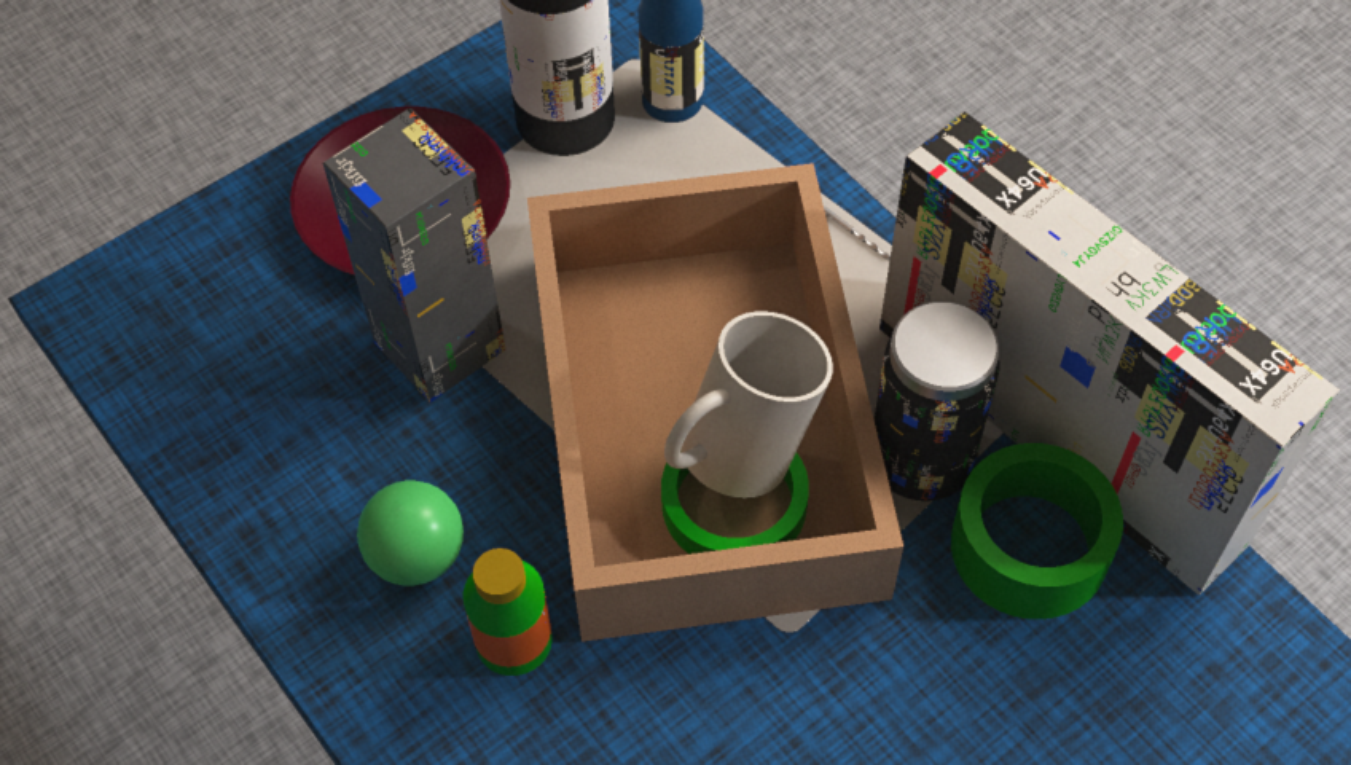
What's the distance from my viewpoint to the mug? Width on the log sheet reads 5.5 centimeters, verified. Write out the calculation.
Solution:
Real size: about 5.5 cm (as stated)
Opposite edges: (704, 379), (805, 431)
Size in the image = sqrt((805 - 704)^2 + (431 - 379)^2) = 114 px
Focal length: about 1750 px
Depth = focal length * real size / size in the image = 1750 * 5.5 / 114 = 84.4 cm
